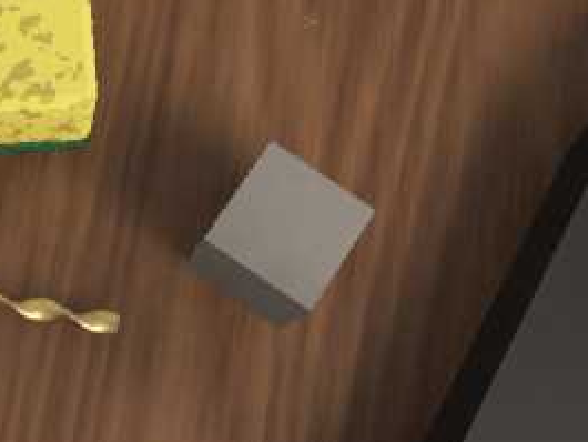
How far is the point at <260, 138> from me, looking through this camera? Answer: 220 mm
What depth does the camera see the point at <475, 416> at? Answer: 196 mm
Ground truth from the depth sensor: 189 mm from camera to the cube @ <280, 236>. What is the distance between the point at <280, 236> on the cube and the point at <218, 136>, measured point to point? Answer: 38 mm
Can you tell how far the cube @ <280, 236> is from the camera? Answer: 189 mm
